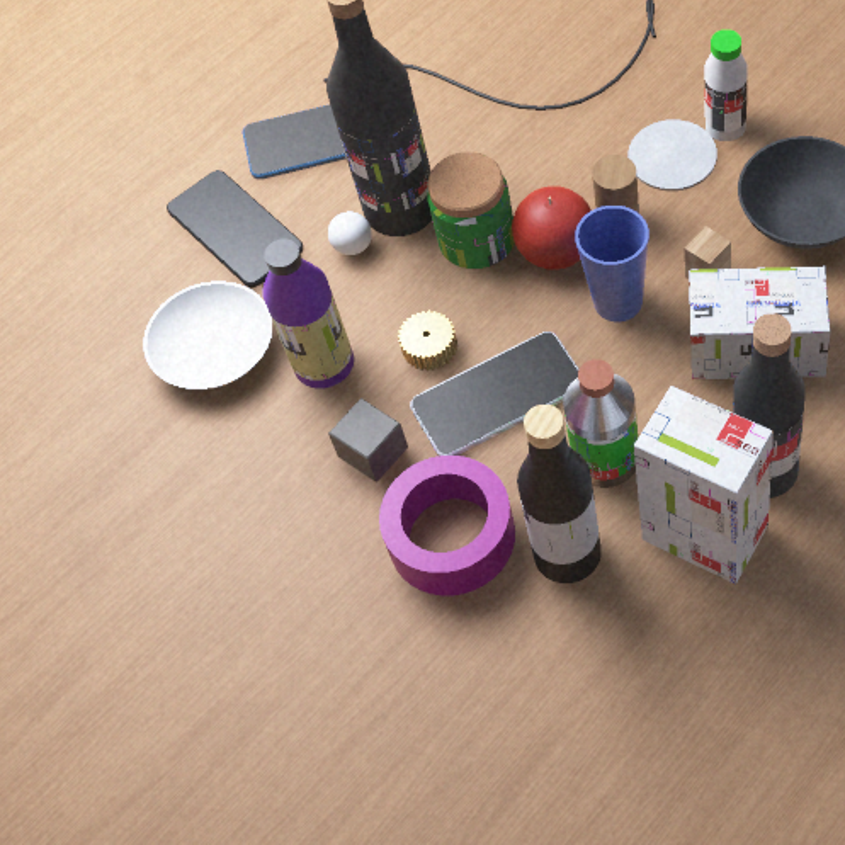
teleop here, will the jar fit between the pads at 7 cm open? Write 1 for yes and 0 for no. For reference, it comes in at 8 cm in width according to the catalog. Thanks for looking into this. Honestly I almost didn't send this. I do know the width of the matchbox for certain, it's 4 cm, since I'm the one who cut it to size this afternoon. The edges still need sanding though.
0.
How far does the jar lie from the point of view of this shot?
The depth is 161 cm.
